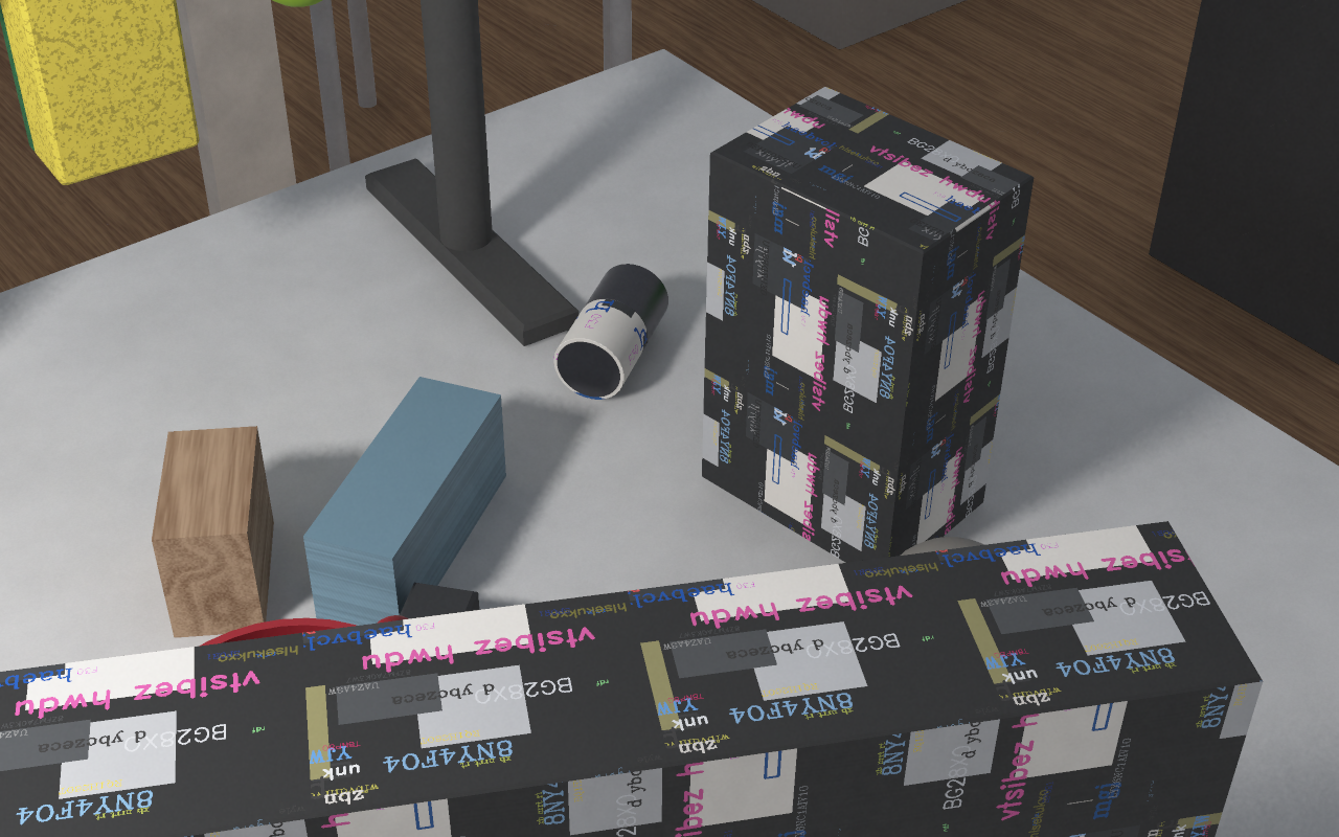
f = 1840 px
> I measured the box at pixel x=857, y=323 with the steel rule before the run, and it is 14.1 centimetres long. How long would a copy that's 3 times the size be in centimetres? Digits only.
42.3
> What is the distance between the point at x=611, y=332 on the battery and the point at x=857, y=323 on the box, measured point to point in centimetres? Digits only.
13.5
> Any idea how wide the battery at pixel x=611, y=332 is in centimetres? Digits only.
2.6
